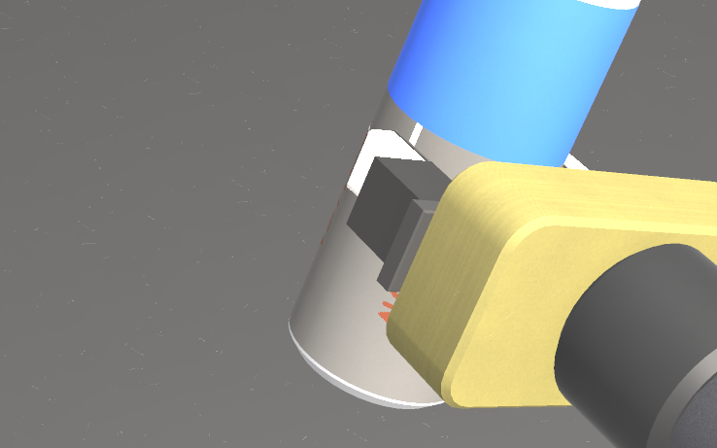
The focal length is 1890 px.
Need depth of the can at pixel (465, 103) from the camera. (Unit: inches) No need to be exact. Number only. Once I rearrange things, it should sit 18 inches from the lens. 19
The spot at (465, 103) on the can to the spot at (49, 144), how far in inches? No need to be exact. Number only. 55
